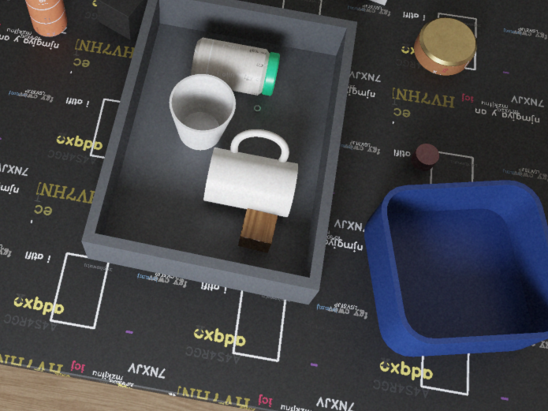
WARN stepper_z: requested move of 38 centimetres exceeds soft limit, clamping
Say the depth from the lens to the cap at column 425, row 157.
The depth is 101.9 centimetres.

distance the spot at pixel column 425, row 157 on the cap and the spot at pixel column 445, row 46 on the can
Somewhere around 18.1 centimetres.

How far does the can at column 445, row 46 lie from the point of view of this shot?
Close to 107.5 centimetres.

